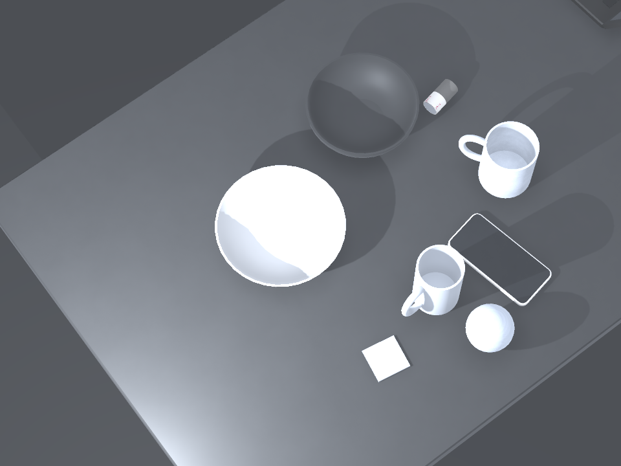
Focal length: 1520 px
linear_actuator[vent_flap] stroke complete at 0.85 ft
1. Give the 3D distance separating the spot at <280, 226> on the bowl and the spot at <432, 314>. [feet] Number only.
0.8
